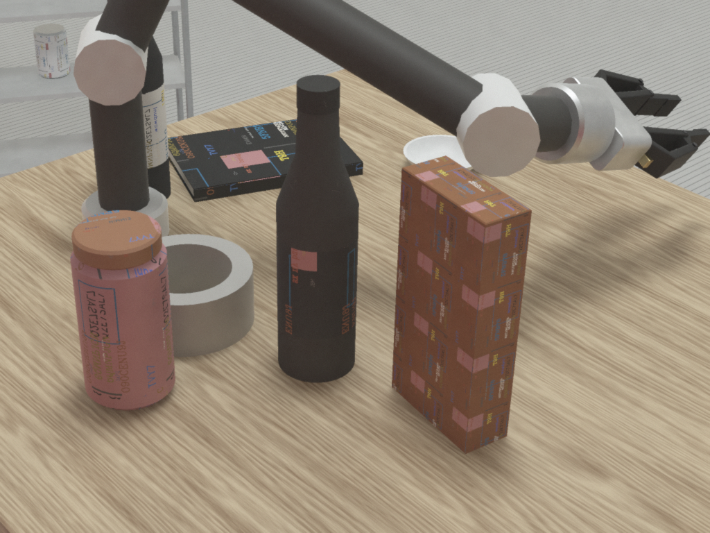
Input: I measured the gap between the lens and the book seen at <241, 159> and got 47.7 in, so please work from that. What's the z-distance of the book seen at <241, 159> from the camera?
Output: 47.7 in
